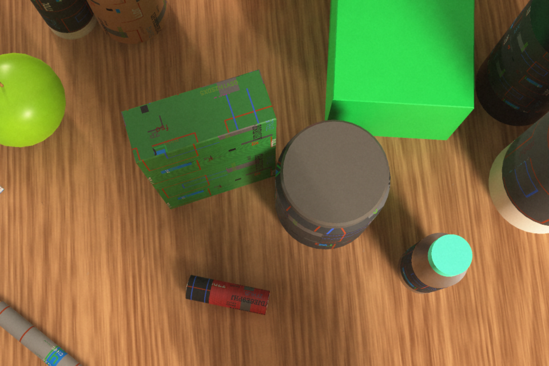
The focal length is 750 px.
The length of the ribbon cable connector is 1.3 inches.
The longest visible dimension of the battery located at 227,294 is 2.8 inches.
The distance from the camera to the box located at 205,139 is 19.7 inches.
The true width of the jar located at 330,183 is 3.4 inches.
